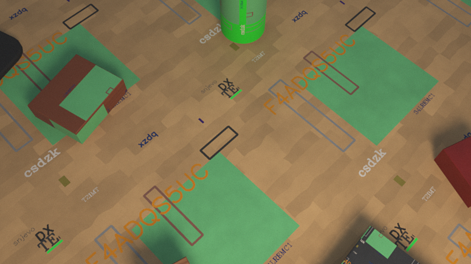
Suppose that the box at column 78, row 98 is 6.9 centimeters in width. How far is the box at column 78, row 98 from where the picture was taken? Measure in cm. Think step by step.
Actual span: about 6.9 cm (as stated)
Edges: (54, 77), (103, 118)
Span in pixels = sqrt((103 - 54)^2 + (118 - 77)^2) = 64 px
Focal length: about 490 px
Distance = focal length * actual span / span in pixels = 490 * 6.9 / 64 = 52.8 cm
